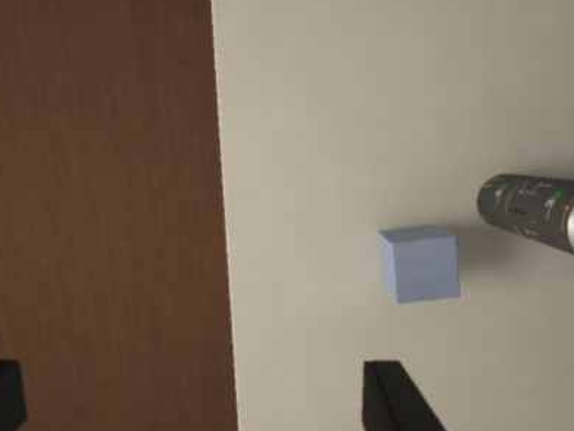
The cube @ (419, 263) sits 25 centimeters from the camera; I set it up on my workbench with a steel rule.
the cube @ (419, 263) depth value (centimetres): 25
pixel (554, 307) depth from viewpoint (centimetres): 29.8
